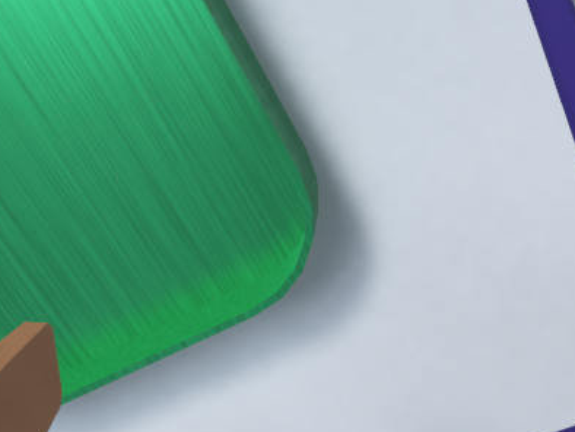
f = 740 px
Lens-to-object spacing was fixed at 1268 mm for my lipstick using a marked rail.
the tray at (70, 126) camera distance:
224 mm
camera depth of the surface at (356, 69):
213 mm
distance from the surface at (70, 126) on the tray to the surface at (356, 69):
86 mm
